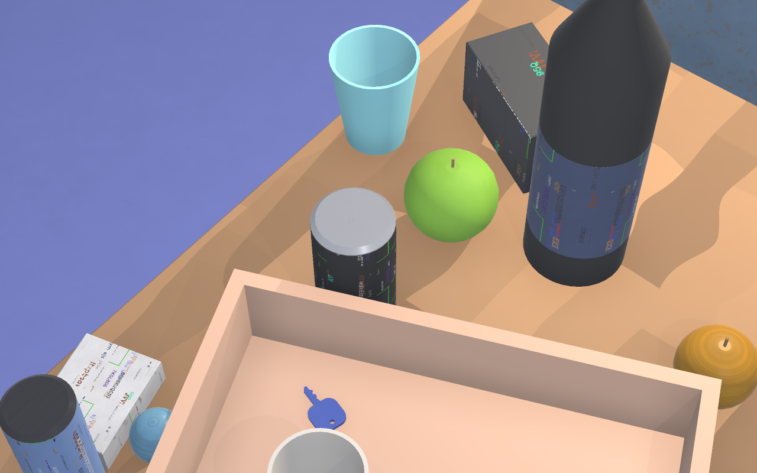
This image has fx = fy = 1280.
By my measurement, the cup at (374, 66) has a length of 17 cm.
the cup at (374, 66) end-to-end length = 17 cm
